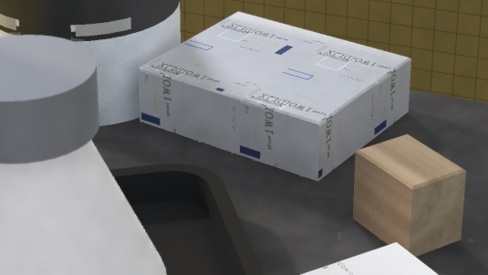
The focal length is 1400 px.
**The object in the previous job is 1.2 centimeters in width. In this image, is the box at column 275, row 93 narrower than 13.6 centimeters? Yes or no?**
Yes.

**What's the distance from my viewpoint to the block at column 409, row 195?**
~48.8 centimeters.

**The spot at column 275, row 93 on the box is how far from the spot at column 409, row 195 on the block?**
~9.1 centimeters.

